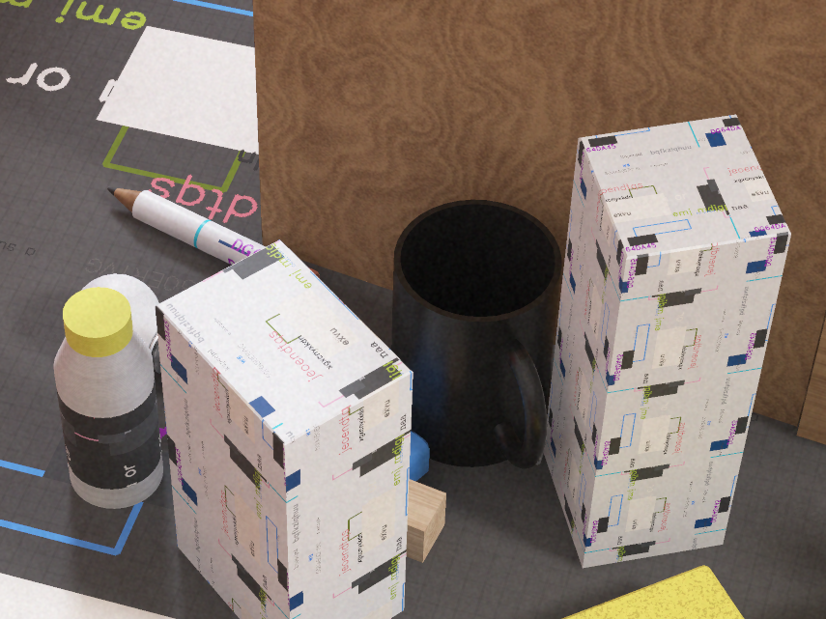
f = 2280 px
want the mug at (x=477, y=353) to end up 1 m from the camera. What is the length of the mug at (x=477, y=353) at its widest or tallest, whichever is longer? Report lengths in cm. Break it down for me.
Distance ≈ 106.5 cm
Edge pixels: (470, 467), (479, 200)
Size in pixels = √((479 − 470)² + (467 − 200)²) = 267 px
Actual size = distance × size in pixels / focal length = 106.5 × 267 / 2280 = 12.5 cm
